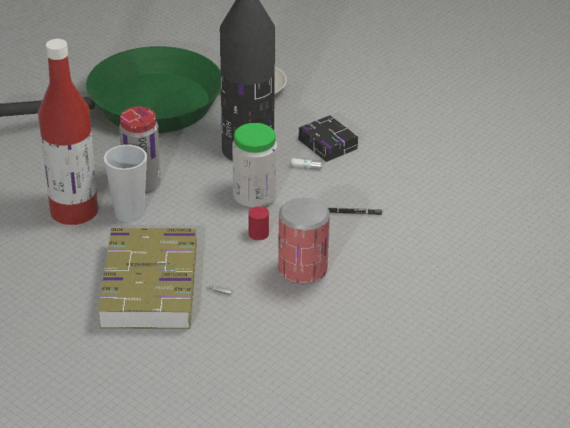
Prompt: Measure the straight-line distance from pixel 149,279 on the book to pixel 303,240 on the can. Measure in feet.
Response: Approximately 0.8 ft.

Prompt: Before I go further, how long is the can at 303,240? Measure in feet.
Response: Approximately 0.4 ft.

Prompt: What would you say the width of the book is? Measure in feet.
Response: Approximately 0.4 ft.

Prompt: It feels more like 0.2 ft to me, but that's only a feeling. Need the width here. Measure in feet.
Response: Approximately 0.4 ft.

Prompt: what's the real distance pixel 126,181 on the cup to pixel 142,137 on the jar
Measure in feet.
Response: Approximately 0.3 ft.

